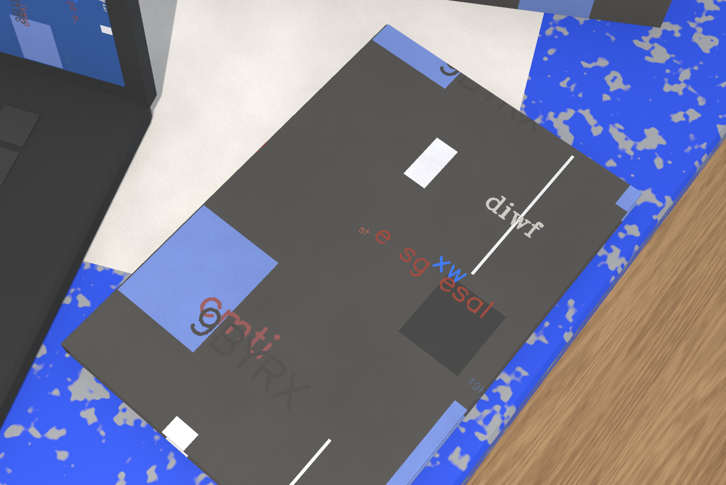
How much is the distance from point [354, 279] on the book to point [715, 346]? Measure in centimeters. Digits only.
85.3
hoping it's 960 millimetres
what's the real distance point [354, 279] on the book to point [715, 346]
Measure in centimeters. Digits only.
85.3
